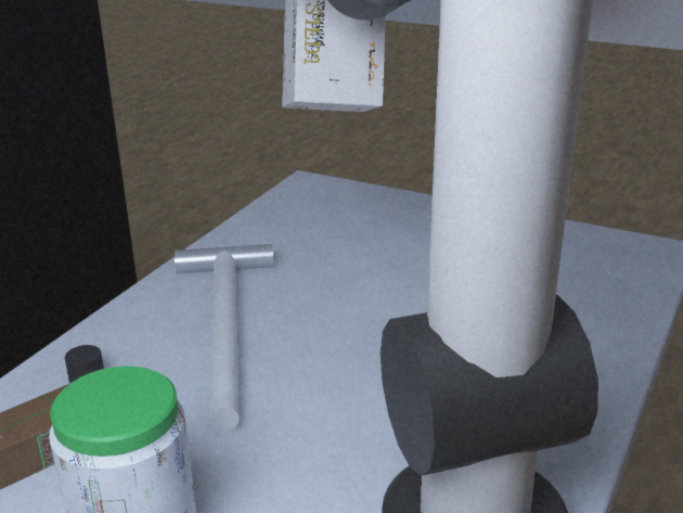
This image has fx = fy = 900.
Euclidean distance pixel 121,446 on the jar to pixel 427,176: 284 cm
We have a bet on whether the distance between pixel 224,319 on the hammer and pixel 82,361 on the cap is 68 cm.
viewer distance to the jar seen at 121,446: 56 cm
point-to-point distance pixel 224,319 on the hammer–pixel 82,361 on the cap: 14 cm
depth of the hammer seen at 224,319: 89 cm
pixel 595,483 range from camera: 71 cm
